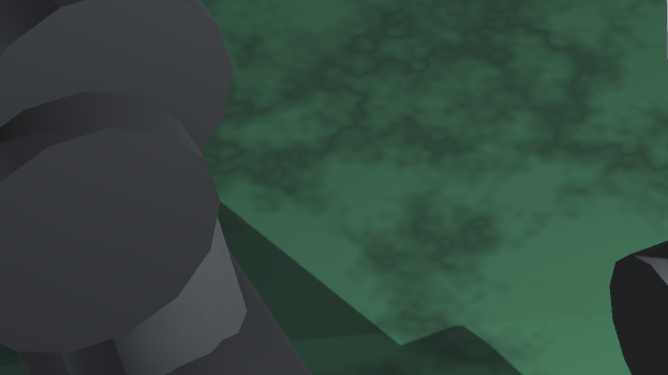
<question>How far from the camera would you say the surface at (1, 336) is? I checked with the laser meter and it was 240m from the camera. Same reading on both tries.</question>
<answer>That 240m doesn't fit this picture. I'd estimate 0.867m.</answer>
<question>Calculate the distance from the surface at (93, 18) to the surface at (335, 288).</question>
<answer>Straight line: 0.37m.</answer>
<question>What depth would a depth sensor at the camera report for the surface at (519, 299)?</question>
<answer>1.176m from the camera.</answer>
